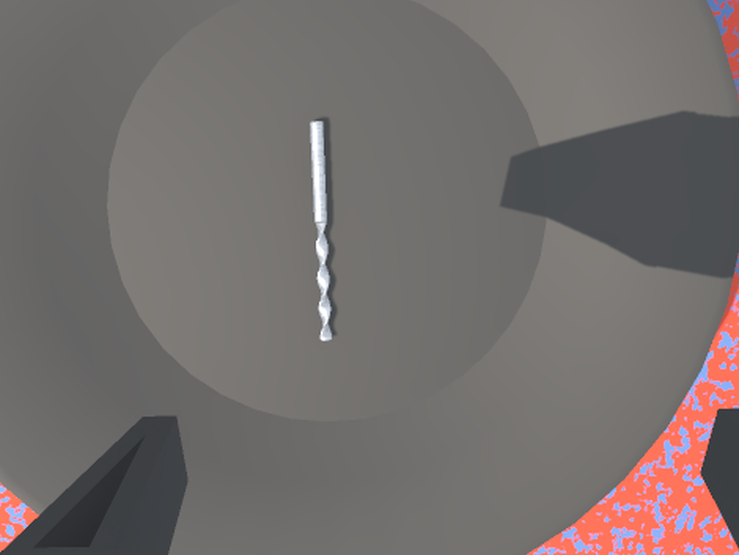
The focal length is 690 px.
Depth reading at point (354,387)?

Roughly 191 mm from the viewpoint.

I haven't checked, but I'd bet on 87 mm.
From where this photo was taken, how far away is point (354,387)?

I'd say 191 mm.

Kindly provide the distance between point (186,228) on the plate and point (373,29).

About 70 mm apart.

